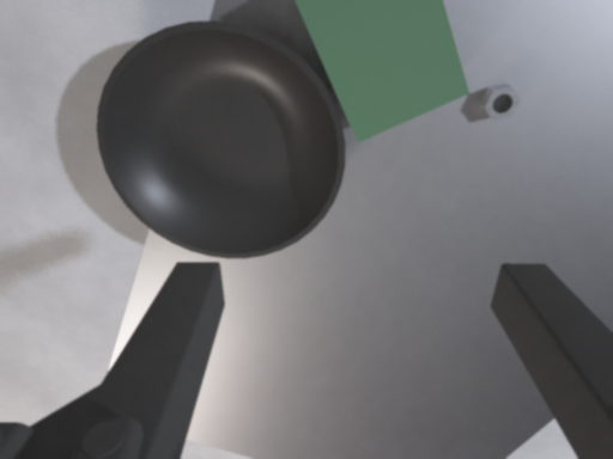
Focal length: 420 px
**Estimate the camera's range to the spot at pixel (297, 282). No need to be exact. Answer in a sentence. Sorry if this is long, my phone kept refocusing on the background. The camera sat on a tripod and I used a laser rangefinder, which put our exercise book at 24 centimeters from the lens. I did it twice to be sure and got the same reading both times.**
That's 24 centimeters.

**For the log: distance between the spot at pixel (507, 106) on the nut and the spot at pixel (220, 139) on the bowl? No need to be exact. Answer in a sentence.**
They're about 13 centimeters apart.

